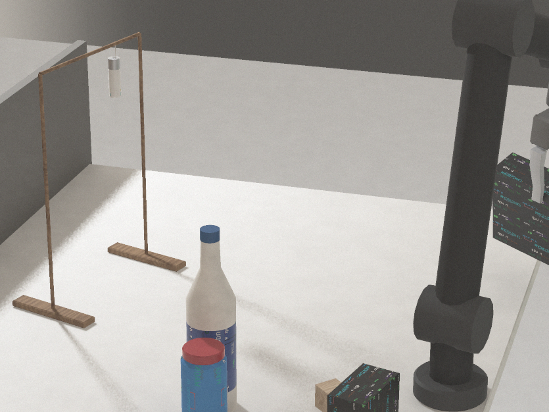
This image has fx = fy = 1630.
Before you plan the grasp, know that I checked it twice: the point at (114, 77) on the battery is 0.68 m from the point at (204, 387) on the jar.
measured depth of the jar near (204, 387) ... 2.42 m
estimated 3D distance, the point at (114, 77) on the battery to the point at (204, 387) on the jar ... 0.68 m
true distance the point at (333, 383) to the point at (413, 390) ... 0.14 m
